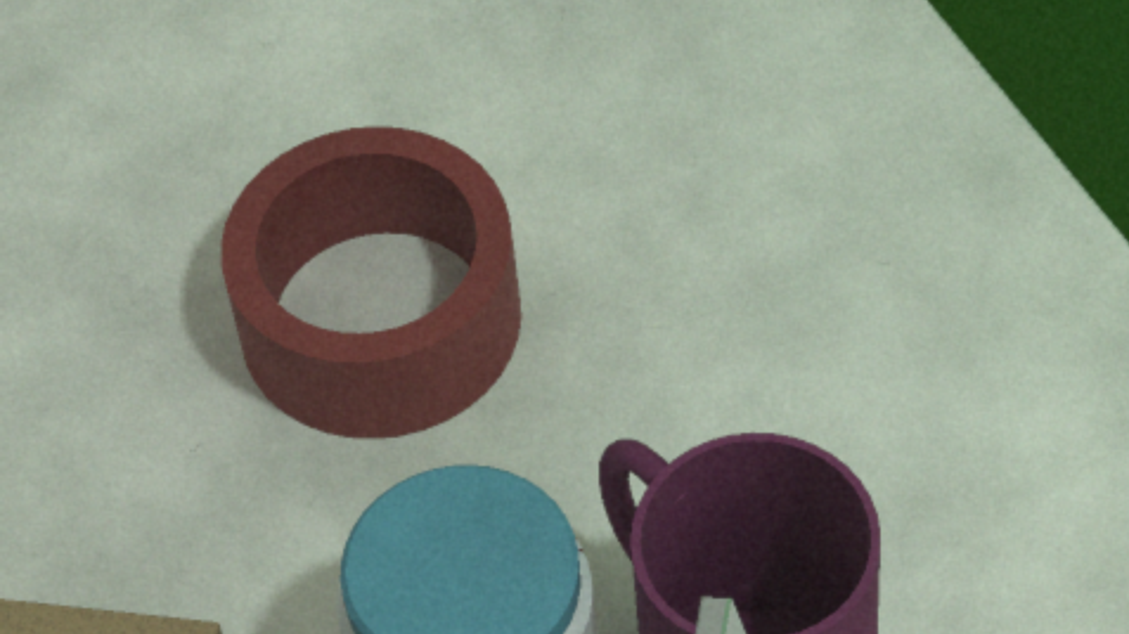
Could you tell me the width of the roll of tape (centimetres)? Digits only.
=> 9.6
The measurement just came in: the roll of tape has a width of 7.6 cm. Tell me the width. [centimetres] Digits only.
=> 7.6
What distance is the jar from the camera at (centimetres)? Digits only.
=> 78.1
